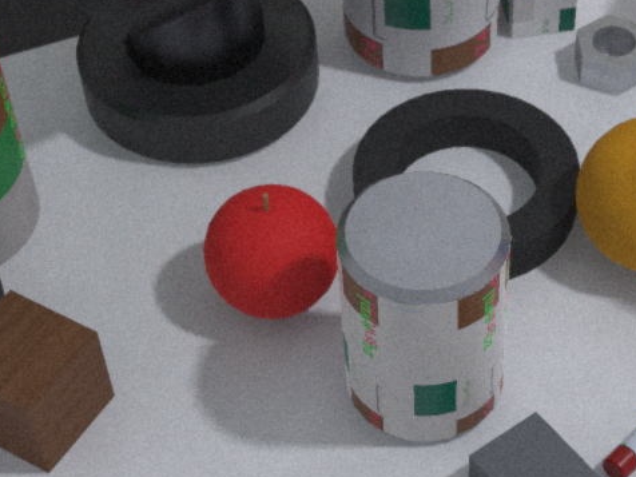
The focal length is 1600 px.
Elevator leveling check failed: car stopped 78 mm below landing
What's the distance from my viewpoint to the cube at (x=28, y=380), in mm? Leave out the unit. 707
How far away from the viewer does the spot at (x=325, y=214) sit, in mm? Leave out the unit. 762
